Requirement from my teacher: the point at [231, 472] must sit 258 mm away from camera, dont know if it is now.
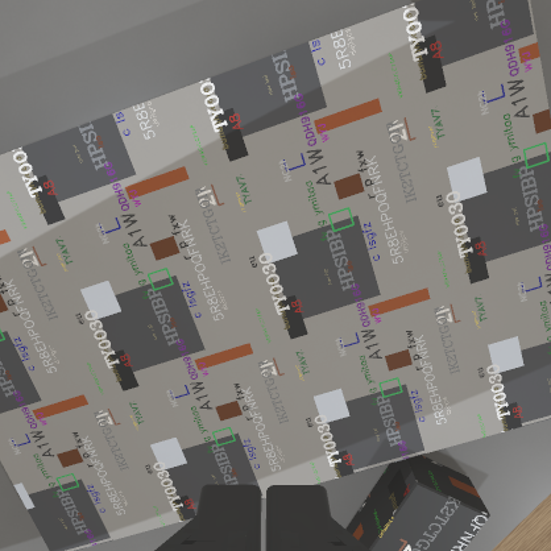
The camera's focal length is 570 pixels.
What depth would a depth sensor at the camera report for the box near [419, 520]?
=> 226 mm
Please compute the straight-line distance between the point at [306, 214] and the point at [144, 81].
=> 76 mm
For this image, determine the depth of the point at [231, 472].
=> 232 mm
